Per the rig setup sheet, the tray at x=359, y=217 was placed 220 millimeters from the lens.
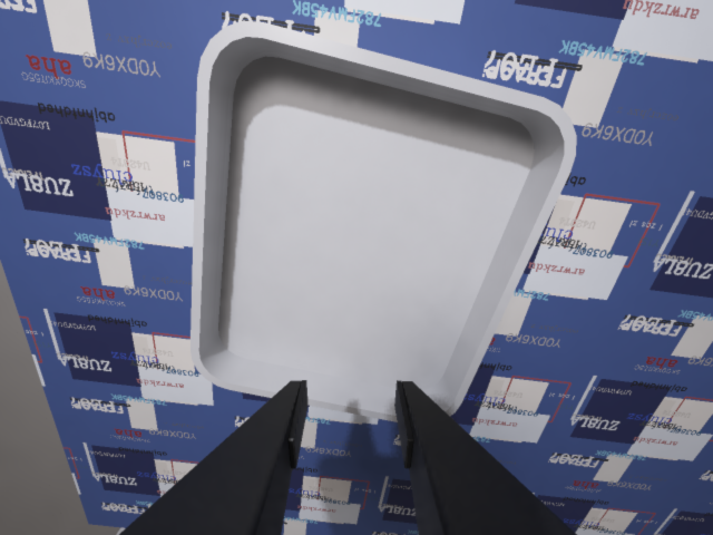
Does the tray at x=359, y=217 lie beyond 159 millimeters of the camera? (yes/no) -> yes
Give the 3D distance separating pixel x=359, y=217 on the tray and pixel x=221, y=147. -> Straight line: 105 millimeters.
